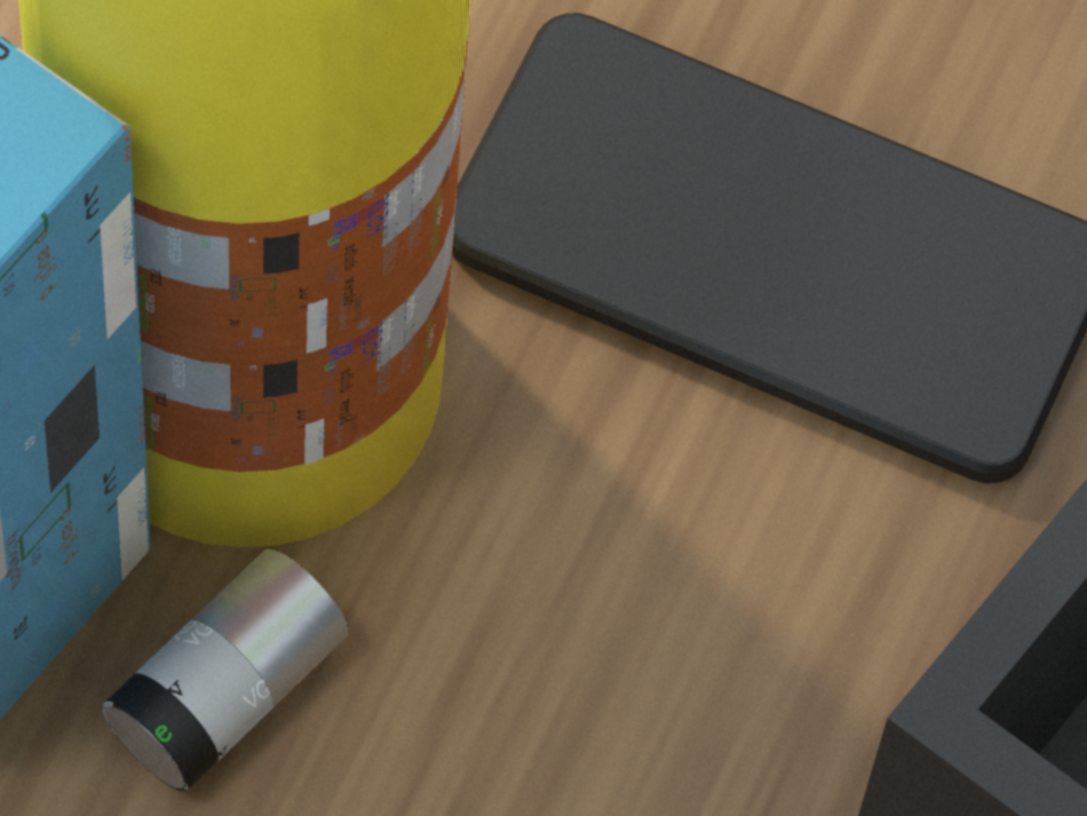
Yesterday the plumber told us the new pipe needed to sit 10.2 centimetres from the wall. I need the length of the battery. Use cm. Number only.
5.4
